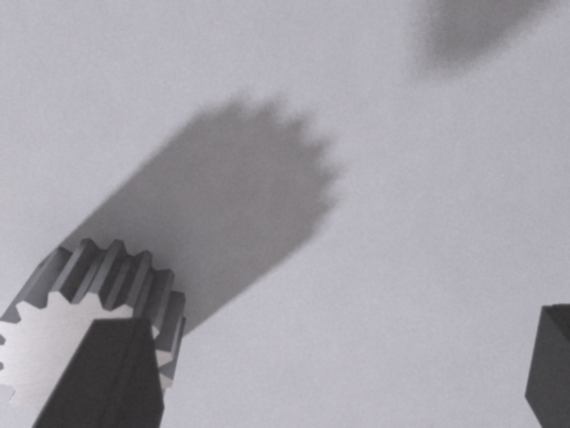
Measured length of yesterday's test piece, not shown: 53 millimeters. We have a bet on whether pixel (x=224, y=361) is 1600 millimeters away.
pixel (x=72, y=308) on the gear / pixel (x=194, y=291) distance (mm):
35
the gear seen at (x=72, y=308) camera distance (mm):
118
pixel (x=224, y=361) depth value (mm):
156
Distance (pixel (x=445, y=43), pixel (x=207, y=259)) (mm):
76
